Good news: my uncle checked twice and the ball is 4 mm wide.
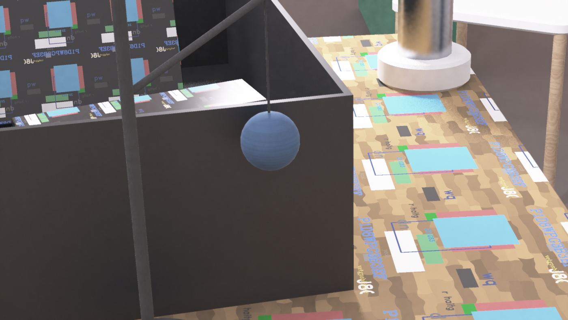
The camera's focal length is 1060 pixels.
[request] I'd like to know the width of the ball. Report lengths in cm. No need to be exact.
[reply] 4 mm can't be right. It looks like about 4cm.
